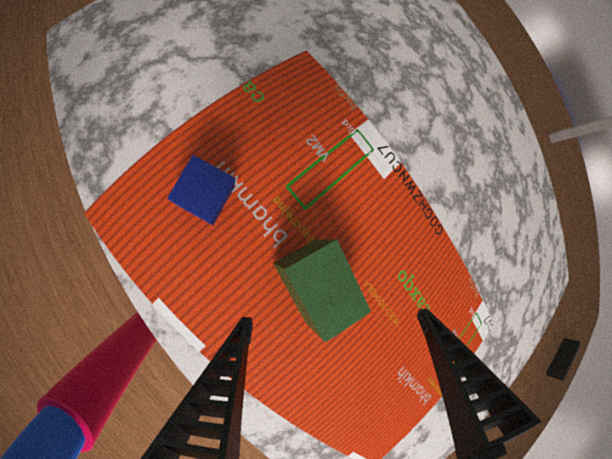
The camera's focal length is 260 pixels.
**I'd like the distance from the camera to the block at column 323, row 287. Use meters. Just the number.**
0.22

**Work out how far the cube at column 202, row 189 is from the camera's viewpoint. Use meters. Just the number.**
0.207

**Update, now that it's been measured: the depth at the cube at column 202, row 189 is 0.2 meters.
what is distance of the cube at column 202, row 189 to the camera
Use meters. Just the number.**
0.2

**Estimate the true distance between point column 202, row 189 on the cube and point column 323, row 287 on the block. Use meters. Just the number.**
0.126

